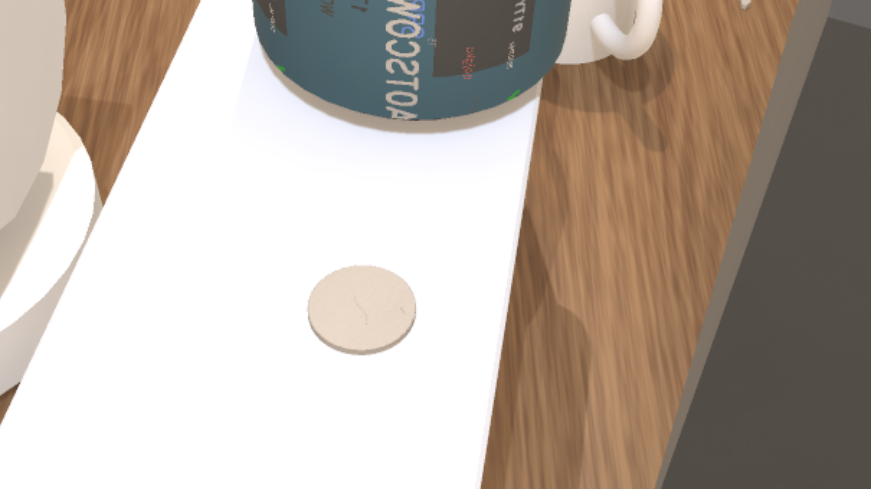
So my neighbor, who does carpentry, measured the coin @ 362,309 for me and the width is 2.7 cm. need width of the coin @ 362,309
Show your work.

Real span = 2.7 cm (from the question)
So the width is 2.7 cm.
